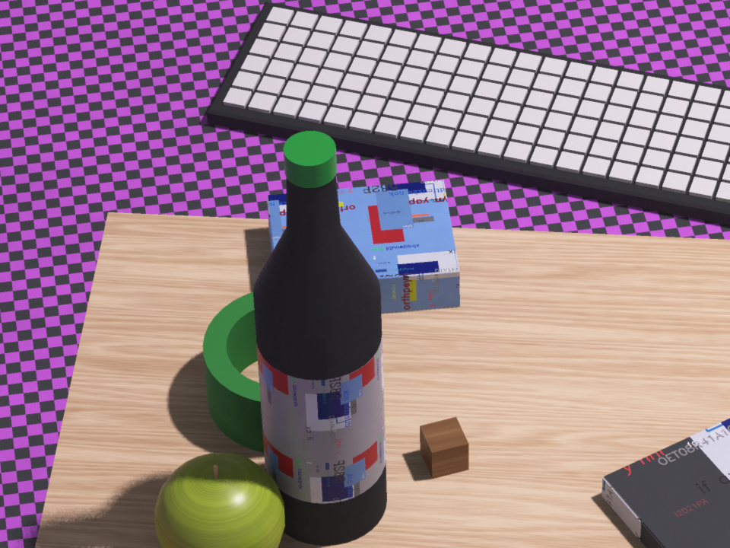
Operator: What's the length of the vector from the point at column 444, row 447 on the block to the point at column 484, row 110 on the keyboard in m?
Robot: 0.33 meters
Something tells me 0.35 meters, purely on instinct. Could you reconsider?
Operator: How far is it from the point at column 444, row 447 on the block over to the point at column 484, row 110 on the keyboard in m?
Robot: 0.33 meters
